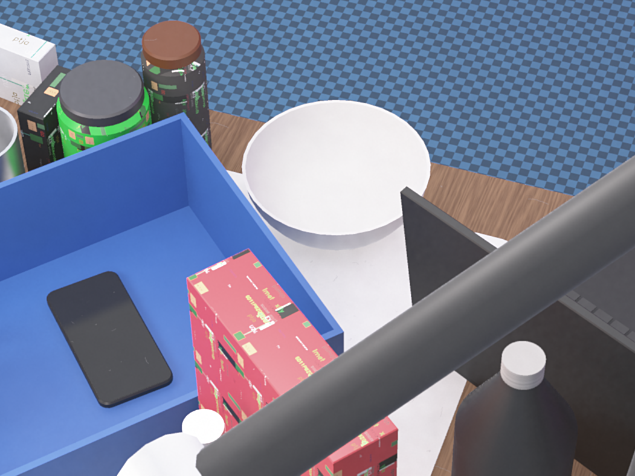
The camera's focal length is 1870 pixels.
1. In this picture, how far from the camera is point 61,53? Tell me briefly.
Measured from the camera, point 61,53 is 2.9 metres away.
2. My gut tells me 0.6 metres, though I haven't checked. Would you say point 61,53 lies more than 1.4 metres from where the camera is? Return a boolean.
true
